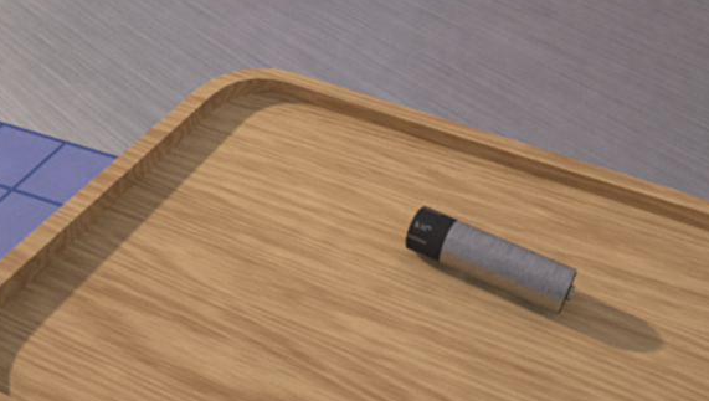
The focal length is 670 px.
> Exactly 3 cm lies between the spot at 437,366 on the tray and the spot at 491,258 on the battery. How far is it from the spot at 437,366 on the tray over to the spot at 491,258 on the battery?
3 cm.
